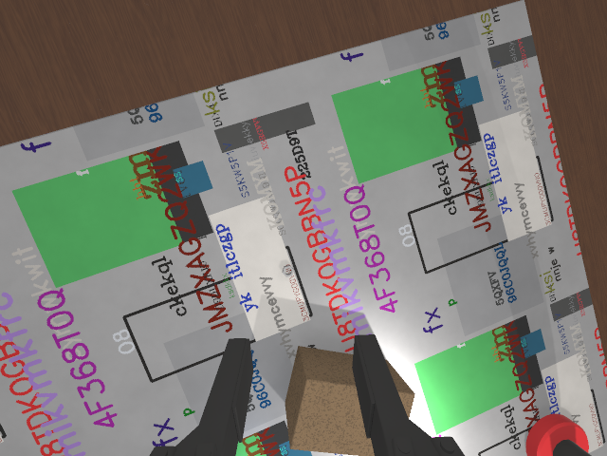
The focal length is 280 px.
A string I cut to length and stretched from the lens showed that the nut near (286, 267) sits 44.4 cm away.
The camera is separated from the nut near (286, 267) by 44.4 cm.
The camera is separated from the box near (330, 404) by 37.9 cm.
